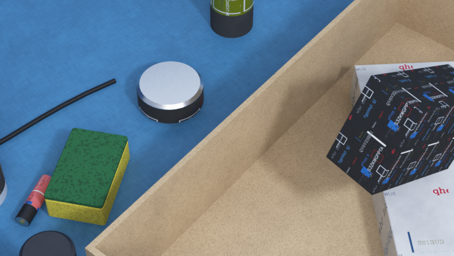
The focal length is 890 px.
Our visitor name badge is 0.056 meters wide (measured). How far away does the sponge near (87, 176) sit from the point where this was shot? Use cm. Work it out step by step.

Physical size ≈ 7.6 cm
Edges: (56, 164), (119, 187)
Size in pixels = sqrt((119 - 56)^2 + (187 - 164)^2) = 67 px
Distance = focal length * physical size / size in pixels = 890 * 7.6 / 67 = 101.0 cm
